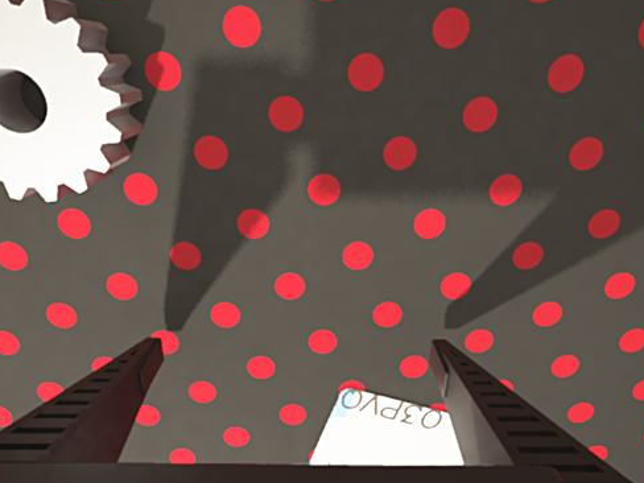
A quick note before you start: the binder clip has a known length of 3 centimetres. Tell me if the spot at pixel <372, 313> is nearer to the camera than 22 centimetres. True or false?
True

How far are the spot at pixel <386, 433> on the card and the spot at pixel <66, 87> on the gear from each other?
roughly 17 centimetres

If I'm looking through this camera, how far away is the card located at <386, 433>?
Looks like 18 centimetres.

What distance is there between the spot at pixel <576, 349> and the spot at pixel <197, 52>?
Around 17 centimetres, point to point.

